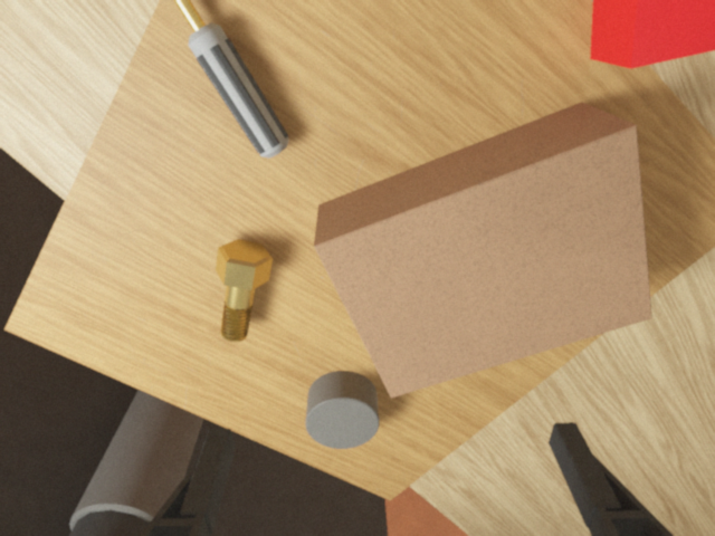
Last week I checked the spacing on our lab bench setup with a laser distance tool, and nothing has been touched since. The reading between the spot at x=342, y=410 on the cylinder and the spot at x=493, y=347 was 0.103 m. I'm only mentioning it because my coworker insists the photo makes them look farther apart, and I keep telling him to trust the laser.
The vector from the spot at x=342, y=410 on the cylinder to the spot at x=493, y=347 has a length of 0.103 m.
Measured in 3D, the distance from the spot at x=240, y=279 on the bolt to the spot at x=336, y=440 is 0.129 m.
